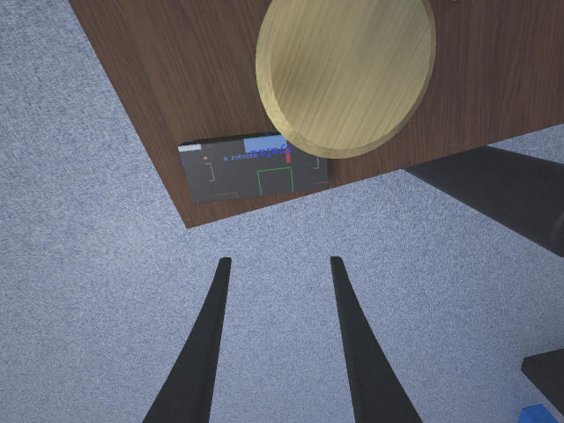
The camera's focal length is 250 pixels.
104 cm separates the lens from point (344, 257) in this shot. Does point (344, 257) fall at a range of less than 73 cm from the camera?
No

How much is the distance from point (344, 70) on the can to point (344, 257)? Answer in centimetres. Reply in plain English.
It comes to 103 cm.

